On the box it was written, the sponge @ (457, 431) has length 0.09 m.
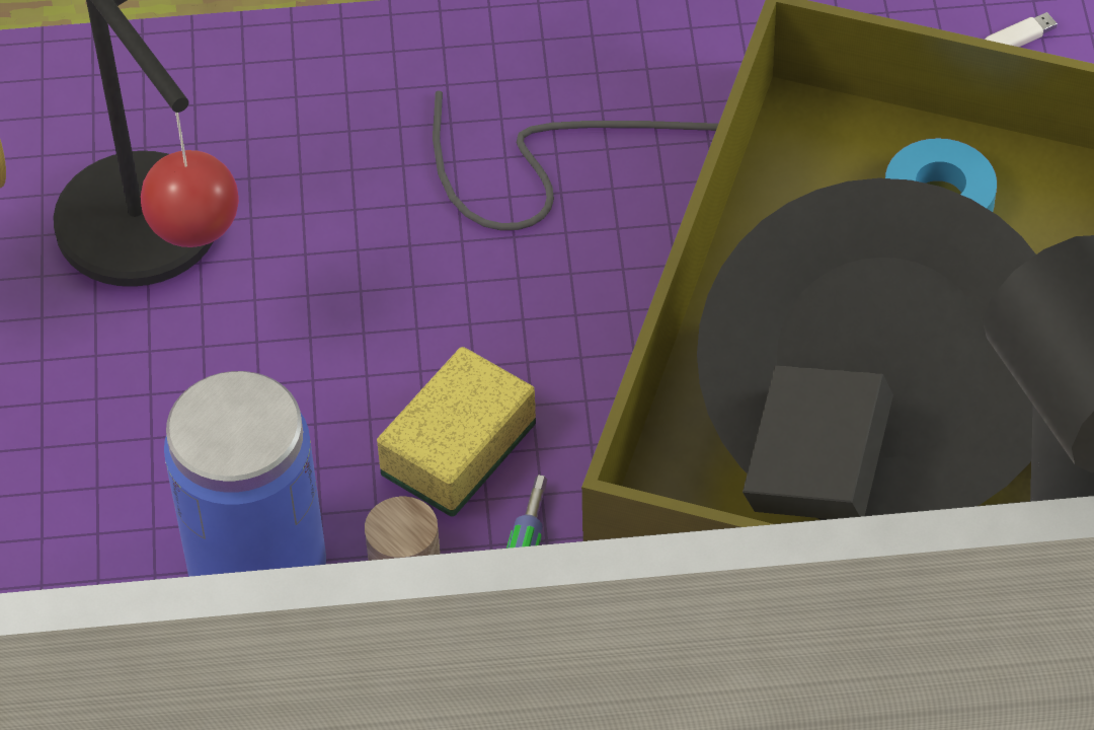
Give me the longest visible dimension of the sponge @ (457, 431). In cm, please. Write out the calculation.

Actual size ~ 9.0 cm (given)
No estimate is needed, so the answer is 9.0 cm.
